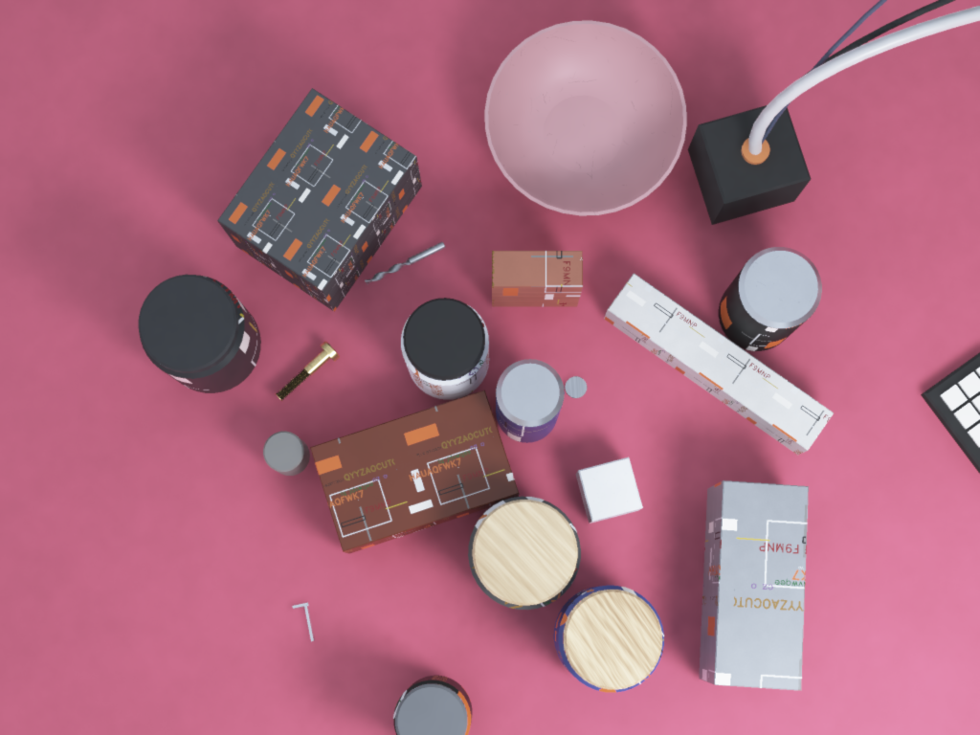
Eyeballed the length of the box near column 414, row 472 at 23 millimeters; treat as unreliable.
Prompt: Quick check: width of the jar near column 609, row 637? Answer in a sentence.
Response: That'd be about 84 millimeters.

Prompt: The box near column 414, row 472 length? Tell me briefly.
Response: About 150 millimeters, I think.

